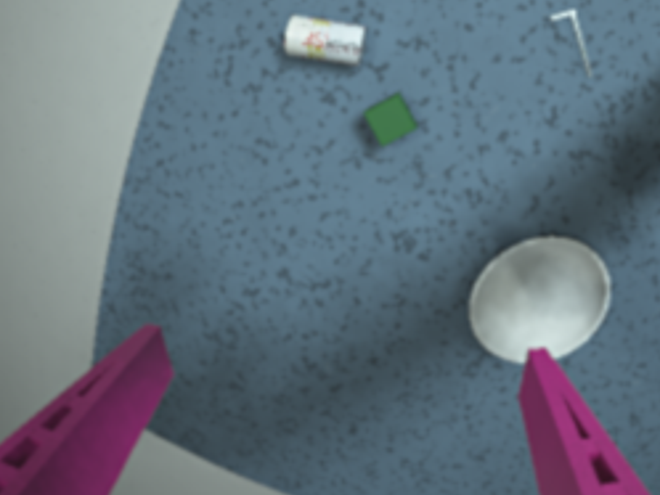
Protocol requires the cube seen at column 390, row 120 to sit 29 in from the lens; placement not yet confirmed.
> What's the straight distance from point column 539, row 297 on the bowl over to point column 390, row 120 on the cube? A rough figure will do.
9 in
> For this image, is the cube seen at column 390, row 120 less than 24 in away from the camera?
yep
